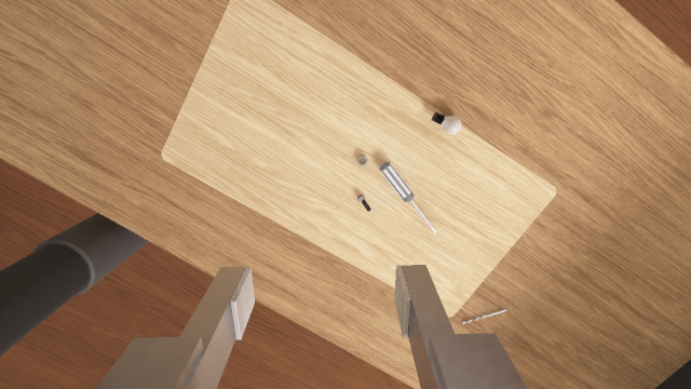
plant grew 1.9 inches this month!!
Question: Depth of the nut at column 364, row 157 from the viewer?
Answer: 17.9 inches

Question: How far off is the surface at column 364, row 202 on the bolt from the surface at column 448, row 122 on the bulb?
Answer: 5.8 inches

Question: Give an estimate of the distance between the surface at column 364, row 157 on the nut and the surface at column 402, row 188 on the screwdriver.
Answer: 2.5 inches

